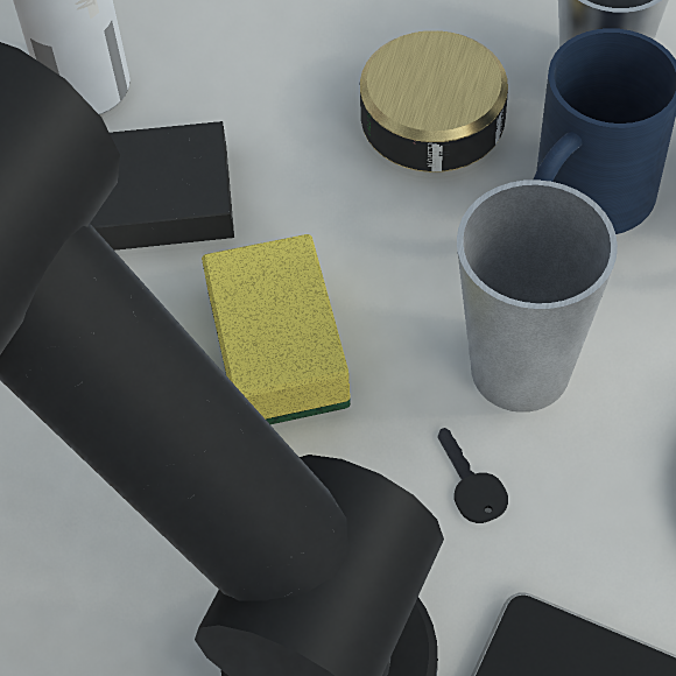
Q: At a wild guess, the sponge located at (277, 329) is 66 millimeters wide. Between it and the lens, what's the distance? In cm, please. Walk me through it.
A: Physical size ≈ 6.0 cm
Edges: (219, 343), (334, 318)
Size in the image = sqrt((334 - 219)^2 + (343 - 318)^2) = 118 px
Focal length ≈ 1480 px
Distance from the camera = focal length * physical size / size in the image = 1480 * 6.0 / 118 = 75.3 cm
